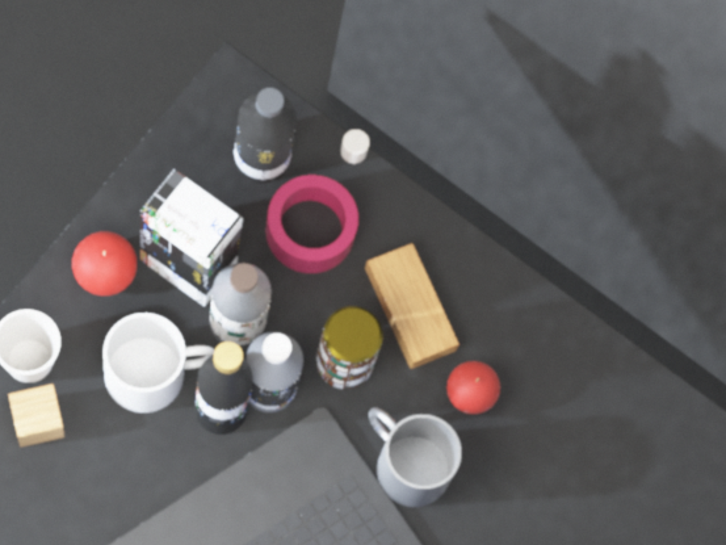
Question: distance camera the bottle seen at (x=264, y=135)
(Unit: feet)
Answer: 8.8

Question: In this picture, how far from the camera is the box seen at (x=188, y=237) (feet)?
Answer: 8.6

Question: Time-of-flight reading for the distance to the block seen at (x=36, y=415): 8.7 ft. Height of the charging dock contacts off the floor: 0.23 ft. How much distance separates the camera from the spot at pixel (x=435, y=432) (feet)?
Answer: 8.8

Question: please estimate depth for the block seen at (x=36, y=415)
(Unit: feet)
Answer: 8.7

